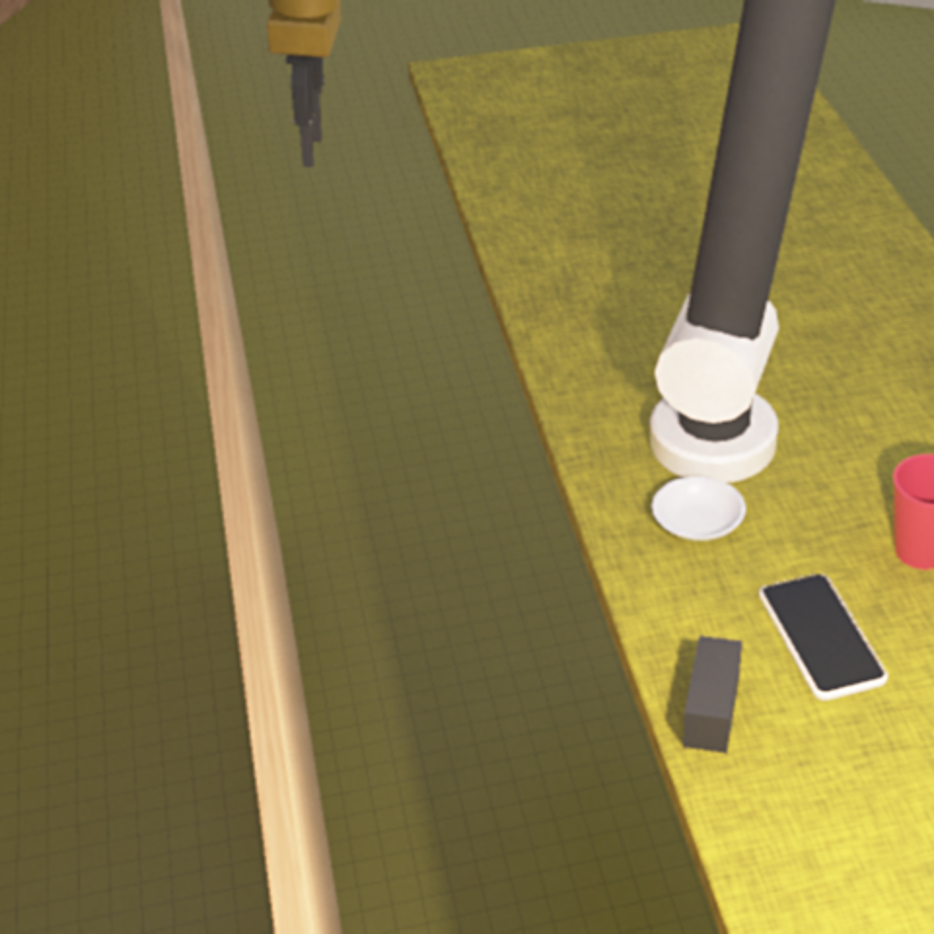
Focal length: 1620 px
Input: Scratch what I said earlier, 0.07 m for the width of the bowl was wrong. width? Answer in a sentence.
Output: Width-wise, the bowl comes in at 0.09 m.
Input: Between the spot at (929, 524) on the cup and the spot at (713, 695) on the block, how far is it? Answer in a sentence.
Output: The spot at (713, 695) on the block and the spot at (929, 524) on the cup are 0.29 m apart.
